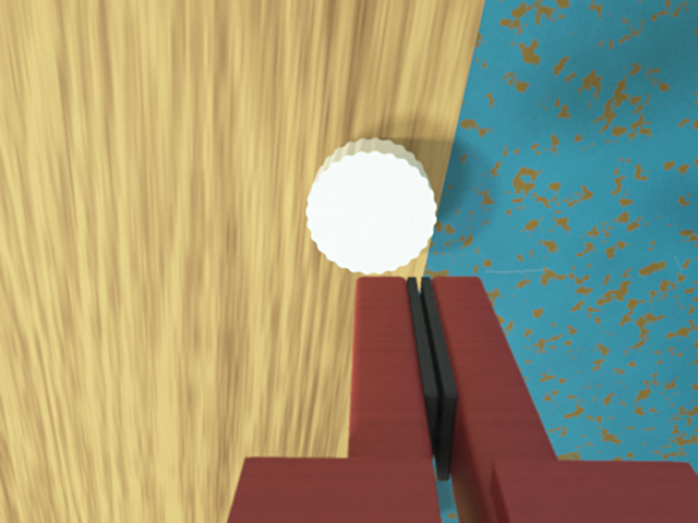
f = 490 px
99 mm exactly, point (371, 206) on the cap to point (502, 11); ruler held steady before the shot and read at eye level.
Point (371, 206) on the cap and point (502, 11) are 99 mm apart.
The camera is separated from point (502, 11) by 209 mm.
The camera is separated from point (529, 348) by 281 mm.
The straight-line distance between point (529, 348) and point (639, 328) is 60 mm.
